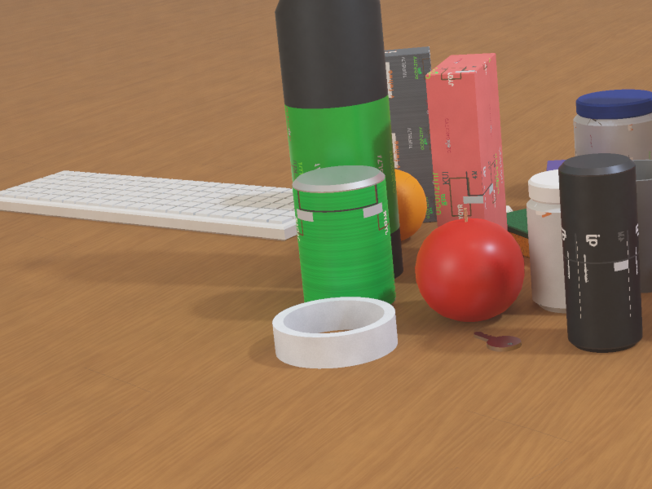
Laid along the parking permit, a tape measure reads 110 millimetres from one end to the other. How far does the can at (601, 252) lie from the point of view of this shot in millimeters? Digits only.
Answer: 1034
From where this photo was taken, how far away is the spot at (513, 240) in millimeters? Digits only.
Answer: 1133
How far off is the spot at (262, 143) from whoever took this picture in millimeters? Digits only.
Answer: 1898
